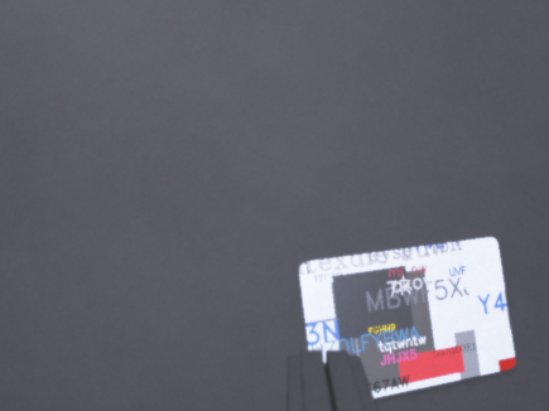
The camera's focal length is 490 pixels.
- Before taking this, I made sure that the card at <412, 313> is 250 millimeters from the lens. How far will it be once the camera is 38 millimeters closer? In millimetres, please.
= 212
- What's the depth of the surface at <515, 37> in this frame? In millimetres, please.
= 279
